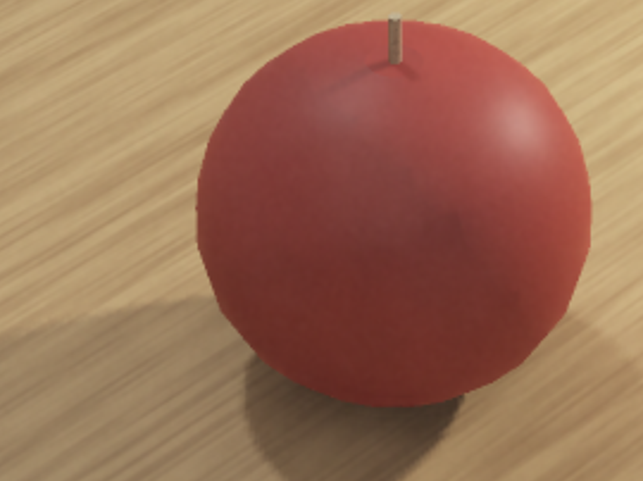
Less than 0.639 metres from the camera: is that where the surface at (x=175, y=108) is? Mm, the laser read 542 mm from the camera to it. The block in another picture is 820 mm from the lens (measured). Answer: Yes.
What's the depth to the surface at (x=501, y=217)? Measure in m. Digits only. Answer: 0.45
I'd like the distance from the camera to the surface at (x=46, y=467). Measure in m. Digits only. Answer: 0.47
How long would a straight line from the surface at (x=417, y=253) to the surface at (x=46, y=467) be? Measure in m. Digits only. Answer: 0.065
